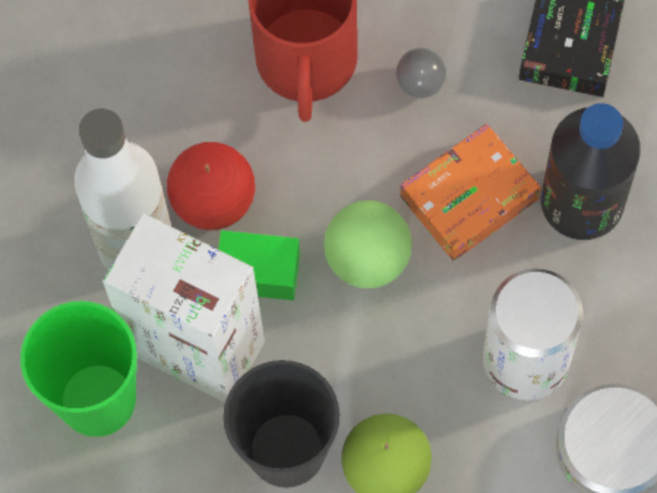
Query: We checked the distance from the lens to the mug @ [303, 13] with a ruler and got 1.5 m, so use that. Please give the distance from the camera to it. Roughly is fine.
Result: 1.5 m
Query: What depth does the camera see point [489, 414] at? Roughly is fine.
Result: around 1.4 m
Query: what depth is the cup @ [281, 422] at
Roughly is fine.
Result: around 1.4 m
